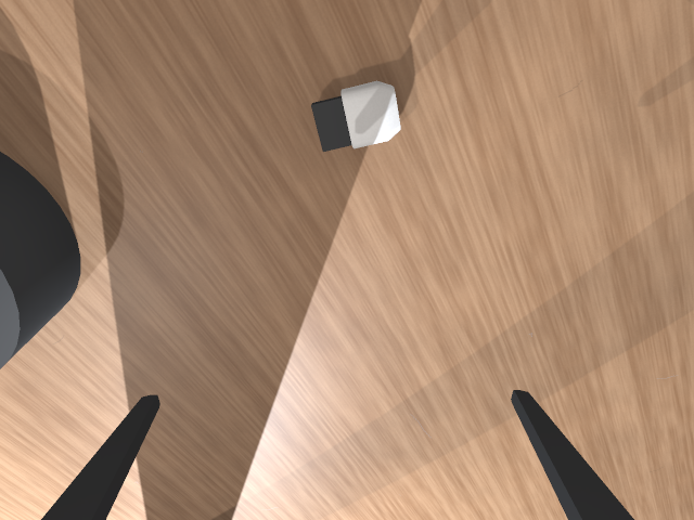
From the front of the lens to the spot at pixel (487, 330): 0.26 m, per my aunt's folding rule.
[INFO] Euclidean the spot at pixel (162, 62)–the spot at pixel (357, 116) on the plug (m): 0.091
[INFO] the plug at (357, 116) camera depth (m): 0.182
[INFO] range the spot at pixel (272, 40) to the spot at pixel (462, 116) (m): 0.094
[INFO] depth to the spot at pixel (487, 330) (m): 0.26
